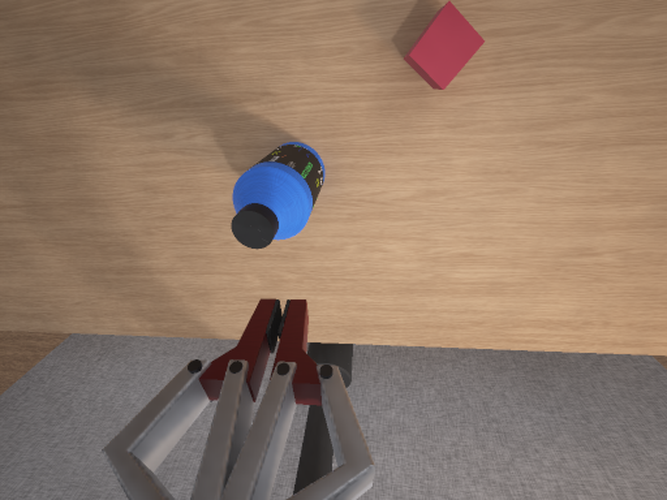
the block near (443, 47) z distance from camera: 19.9 centimetres.
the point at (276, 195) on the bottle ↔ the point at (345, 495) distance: 16.9 centimetres.
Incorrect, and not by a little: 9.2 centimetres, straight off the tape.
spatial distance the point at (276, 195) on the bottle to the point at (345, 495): 9.2 centimetres.
